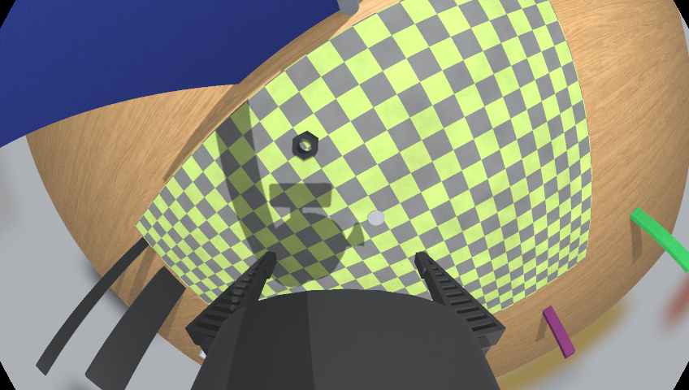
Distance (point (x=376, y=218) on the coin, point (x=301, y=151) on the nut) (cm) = 12
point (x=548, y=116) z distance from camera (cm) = 21
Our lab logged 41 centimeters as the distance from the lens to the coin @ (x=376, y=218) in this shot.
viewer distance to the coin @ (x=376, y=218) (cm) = 41
